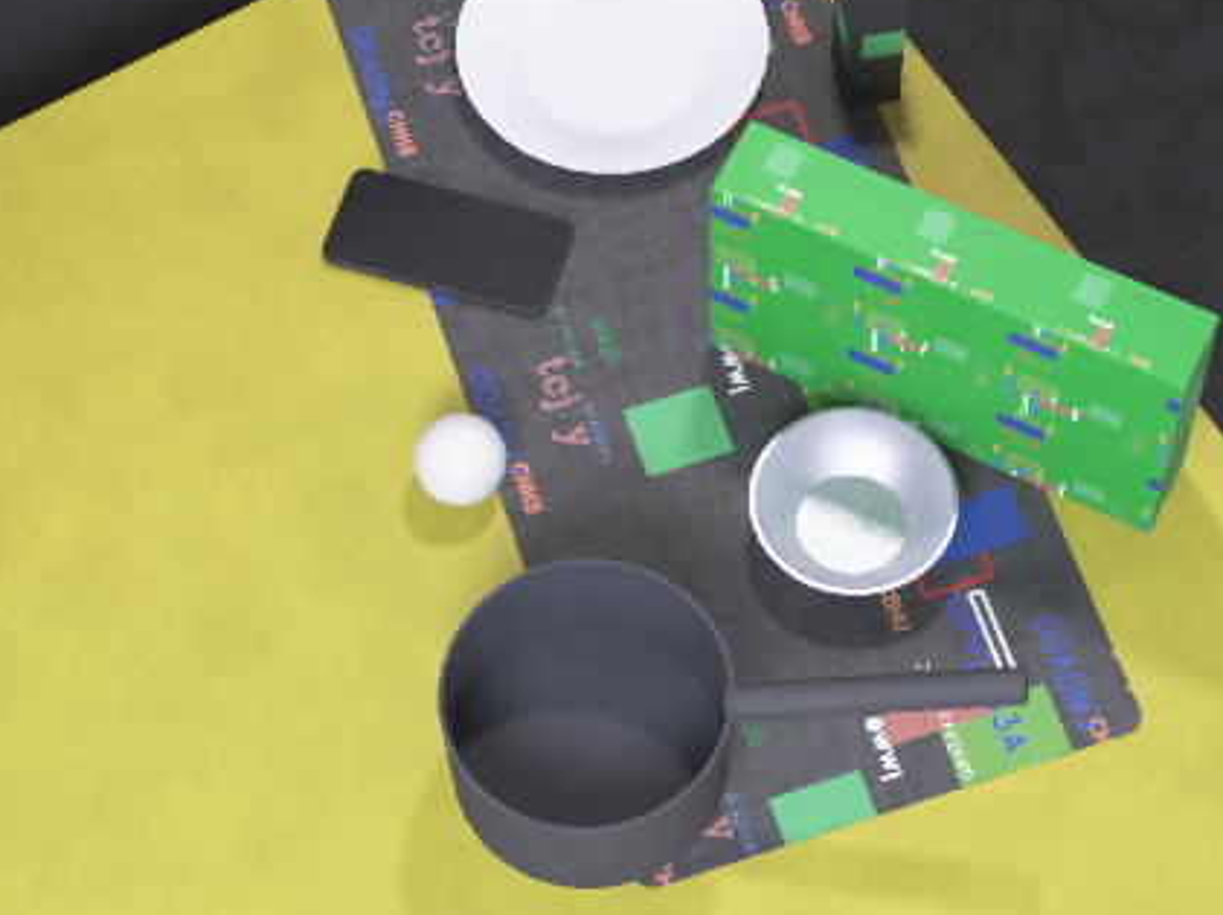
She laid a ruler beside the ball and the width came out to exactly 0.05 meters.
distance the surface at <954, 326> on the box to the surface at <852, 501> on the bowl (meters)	0.15
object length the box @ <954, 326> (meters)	0.28
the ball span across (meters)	0.05
